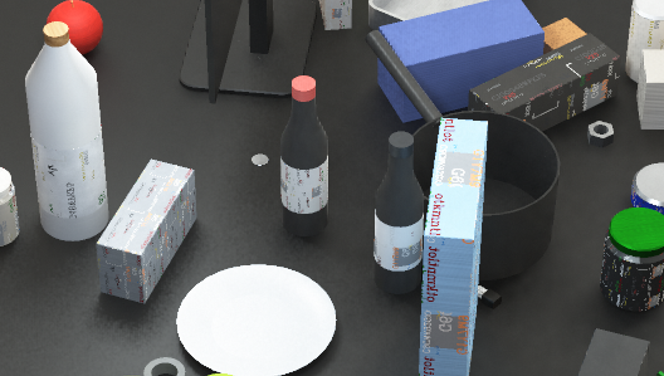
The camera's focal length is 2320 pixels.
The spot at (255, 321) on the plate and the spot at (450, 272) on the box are 1.2 feet apart.
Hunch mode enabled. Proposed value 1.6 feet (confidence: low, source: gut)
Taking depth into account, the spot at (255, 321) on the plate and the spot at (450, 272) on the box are 1.2 feet apart.
